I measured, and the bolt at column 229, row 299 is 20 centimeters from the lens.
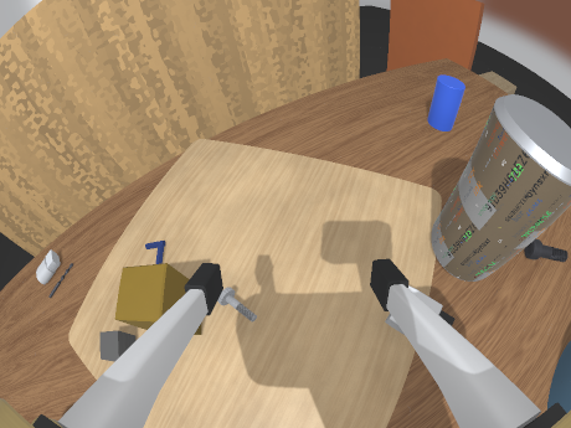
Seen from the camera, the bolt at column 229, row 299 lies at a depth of 20 centimeters.
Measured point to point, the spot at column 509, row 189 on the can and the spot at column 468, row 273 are 10 centimeters apart.
